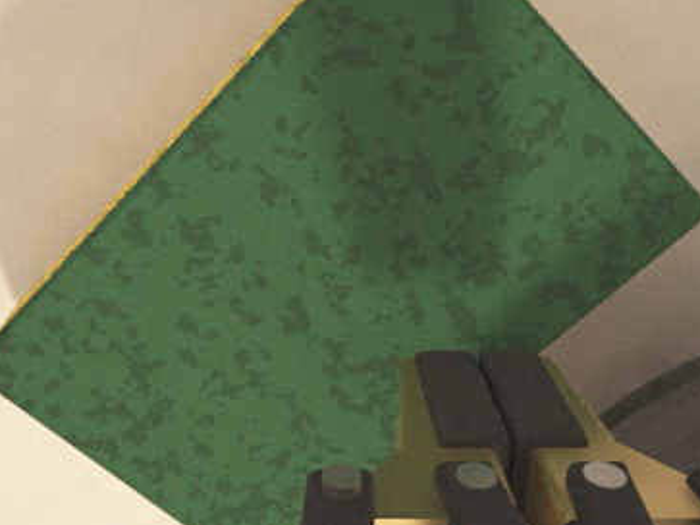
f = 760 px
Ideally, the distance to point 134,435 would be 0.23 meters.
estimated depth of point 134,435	0.14 meters
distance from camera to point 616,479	0.09 meters
